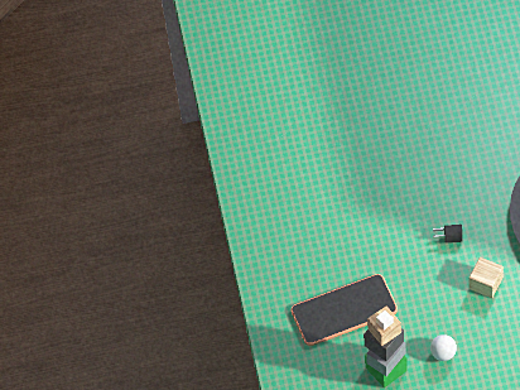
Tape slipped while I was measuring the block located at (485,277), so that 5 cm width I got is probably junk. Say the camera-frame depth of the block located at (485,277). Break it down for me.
True size ~ 4.7 cm
Edge pixels: (472, 270), (499, 284)
Size in pixels = sqrt((499 - 472)**2 + (284 - 270)**2) = 30 px
Focal length ~ 2720 px
Depth = focal length * true size / size in pixels = 2720 * 4.7 / 30 = 426.1 cm
